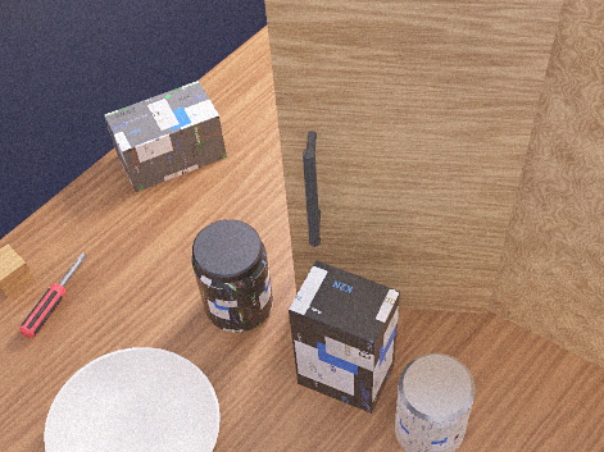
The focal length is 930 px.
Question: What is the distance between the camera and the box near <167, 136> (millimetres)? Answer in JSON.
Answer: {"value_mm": 1085}

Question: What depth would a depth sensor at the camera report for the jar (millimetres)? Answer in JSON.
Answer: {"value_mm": 942}

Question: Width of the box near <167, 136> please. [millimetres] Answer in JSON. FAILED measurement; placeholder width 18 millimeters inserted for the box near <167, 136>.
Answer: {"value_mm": 125}

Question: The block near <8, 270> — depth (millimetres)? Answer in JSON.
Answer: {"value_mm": 1035}

